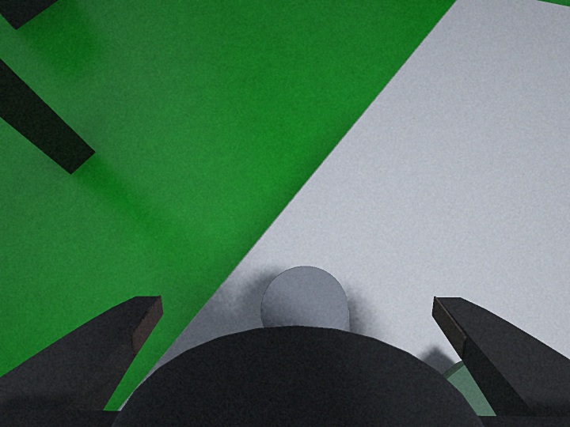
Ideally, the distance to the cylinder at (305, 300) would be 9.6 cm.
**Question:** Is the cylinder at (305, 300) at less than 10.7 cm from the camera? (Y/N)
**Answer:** N

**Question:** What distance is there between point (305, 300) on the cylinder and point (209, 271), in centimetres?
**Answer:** approximately 109.3 cm

